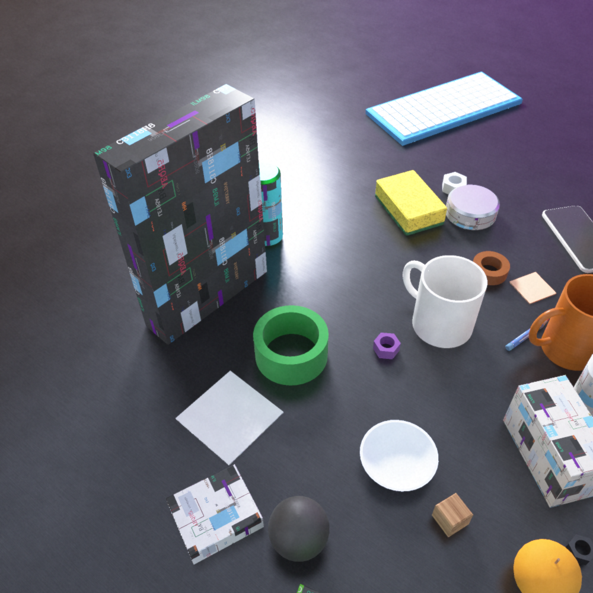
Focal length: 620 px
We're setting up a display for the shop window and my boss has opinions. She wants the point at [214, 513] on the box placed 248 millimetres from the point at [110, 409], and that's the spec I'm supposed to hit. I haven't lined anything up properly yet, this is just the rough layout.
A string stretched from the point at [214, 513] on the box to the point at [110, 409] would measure 218 millimetres.
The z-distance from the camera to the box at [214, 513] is 693 millimetres.
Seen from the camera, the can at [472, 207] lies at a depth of 1025 millimetres.
